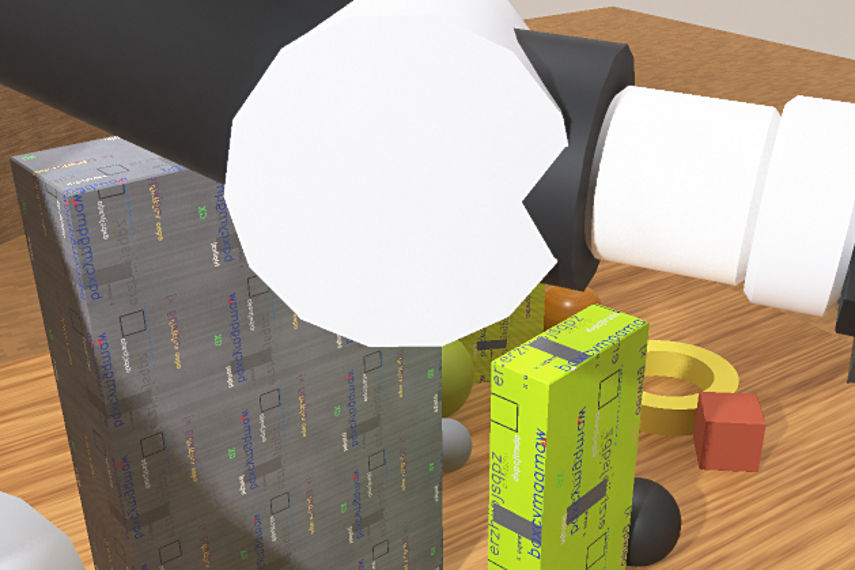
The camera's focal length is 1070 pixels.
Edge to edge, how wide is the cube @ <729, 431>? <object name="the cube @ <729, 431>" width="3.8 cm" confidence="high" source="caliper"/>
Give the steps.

Actual span = 3.8 cm (as stated)
Answer: 3.8 cm
